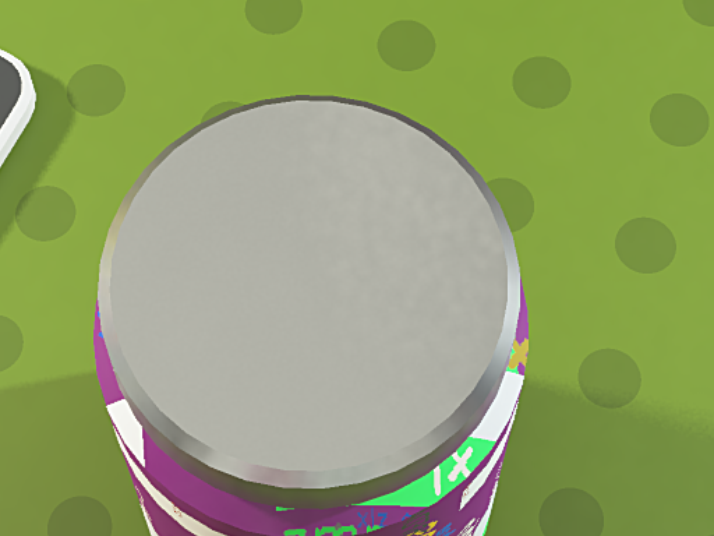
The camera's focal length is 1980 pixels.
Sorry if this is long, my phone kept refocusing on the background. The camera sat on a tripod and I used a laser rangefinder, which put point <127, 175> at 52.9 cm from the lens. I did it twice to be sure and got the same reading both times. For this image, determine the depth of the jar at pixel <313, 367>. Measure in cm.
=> 35.8 cm from the camera.
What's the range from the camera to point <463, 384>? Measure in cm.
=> It's 35.7 cm away.
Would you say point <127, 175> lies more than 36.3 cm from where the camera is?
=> Yep
